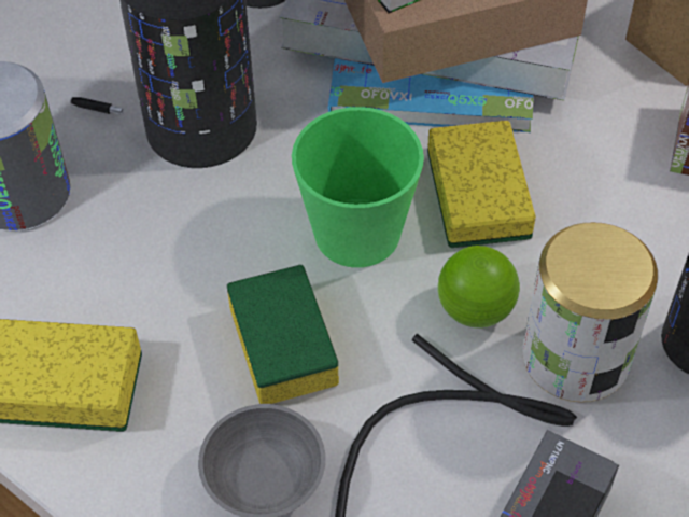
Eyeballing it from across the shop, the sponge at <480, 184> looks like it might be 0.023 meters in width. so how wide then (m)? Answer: 0.066m
